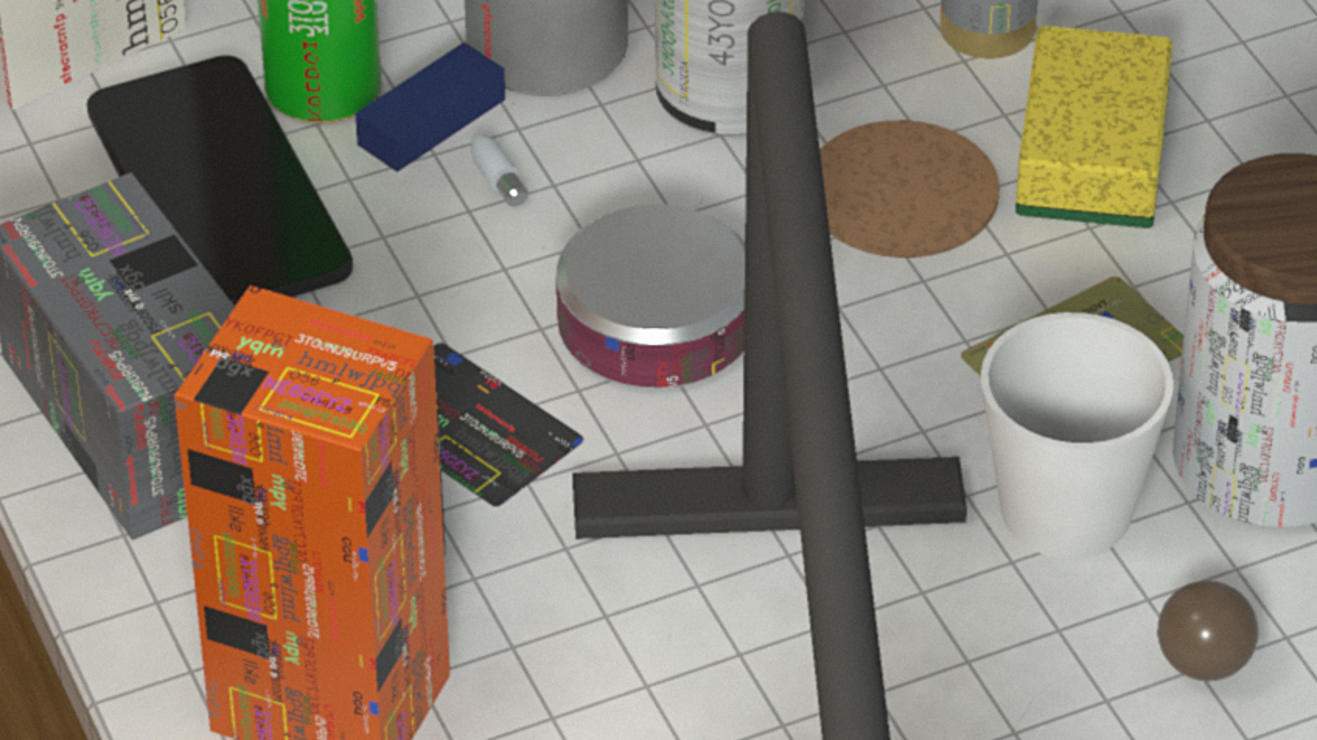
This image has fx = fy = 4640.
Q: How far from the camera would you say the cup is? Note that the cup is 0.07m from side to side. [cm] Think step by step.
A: True size = 7.0 cm (from the question)
Edges: (991, 447), (1163, 421)
Size in the image = sqrt((1163 - 991)^2 + (447 - 421)^2) = 174 px
Depth = focal length * true size / size in the image = 4640 * 7.0 / 174 = 186.7 cm
